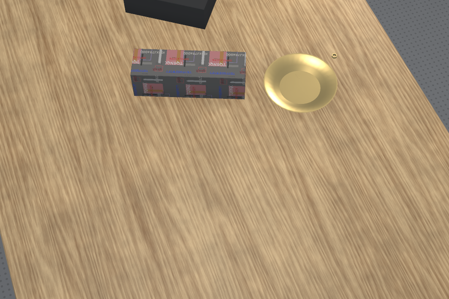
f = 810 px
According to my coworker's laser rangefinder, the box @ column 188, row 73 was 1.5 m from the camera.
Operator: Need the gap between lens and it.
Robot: 1.5 m
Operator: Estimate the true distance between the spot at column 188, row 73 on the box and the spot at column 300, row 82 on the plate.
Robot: 0.22 m
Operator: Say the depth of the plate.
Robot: 1.57 m
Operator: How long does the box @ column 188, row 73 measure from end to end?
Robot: 0.21 m
